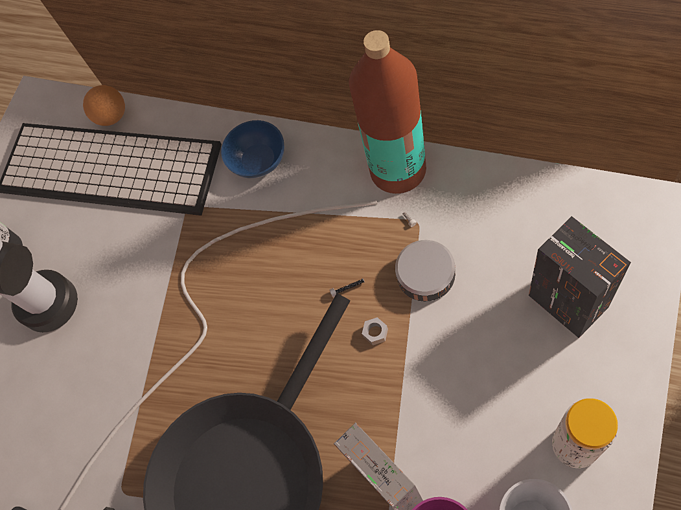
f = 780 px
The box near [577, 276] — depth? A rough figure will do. 93 cm
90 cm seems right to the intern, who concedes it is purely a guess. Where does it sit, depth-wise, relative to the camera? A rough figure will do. 93 cm
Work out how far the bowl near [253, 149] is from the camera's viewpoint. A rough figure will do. 126 cm
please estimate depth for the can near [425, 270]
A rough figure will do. 110 cm
